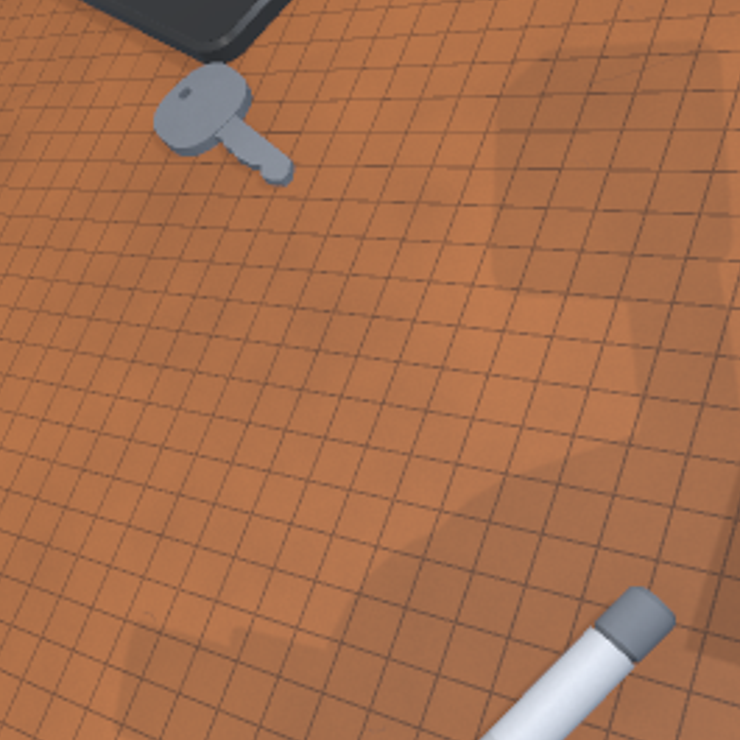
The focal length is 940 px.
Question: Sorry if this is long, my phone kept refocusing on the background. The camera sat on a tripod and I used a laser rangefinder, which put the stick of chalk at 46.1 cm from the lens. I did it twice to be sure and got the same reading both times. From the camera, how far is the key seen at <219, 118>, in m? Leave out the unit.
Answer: 0.261

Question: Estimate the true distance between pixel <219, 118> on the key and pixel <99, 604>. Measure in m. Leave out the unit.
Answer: 0.135

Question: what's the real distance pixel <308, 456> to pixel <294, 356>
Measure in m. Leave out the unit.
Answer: 0.027

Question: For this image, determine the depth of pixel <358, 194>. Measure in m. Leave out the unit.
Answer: 0.234

